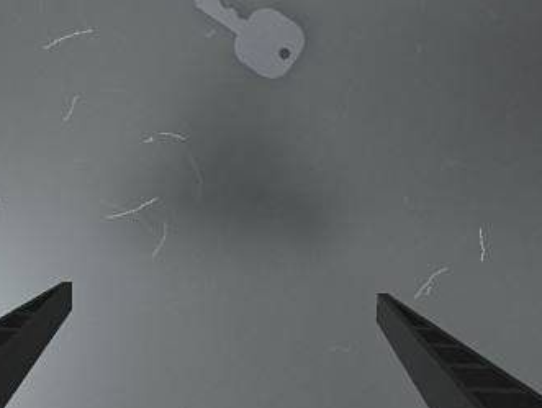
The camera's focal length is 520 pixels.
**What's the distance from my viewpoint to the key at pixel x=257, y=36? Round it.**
The camera is 18 cm from the key at pixel x=257, y=36.

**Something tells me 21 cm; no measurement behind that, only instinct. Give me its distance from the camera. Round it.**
Maybe 18 cm.

